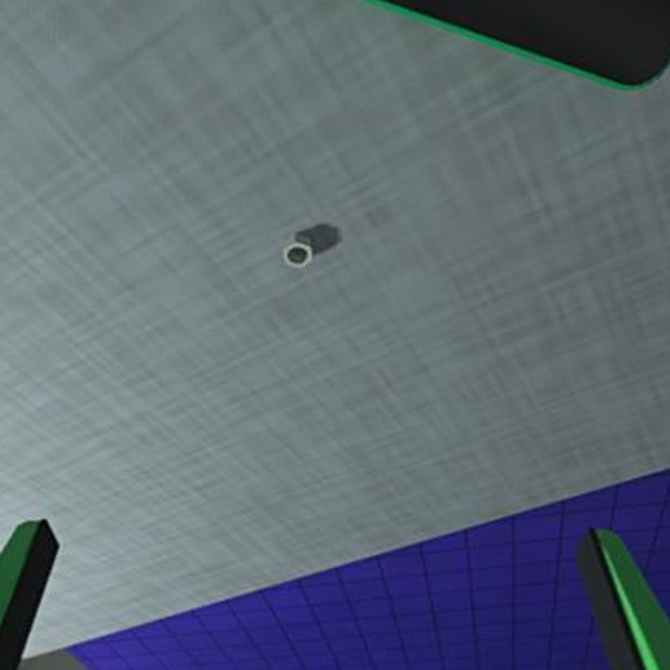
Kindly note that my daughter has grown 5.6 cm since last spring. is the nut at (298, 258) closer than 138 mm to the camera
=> No
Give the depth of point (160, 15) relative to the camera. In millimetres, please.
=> Approx. 164 mm
